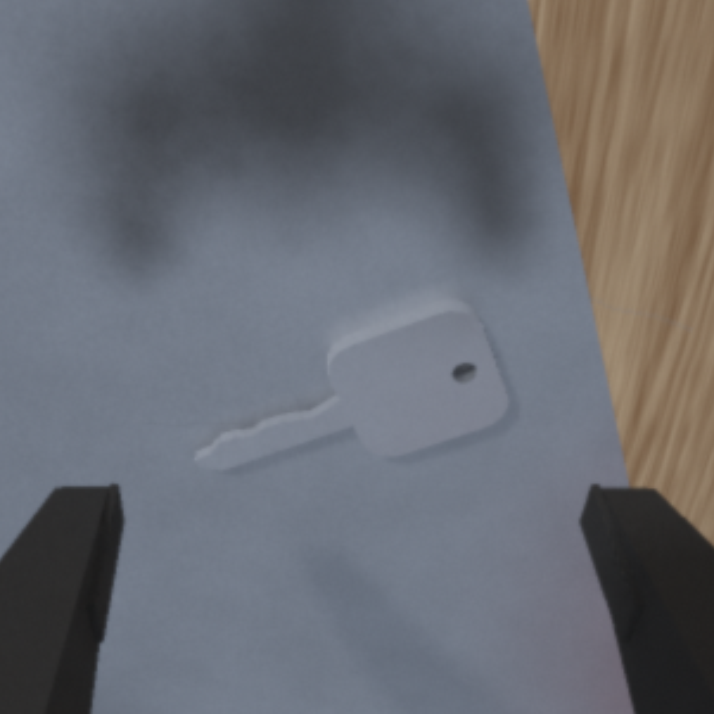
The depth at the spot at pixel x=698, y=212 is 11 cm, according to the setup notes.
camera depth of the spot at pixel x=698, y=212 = 11 cm
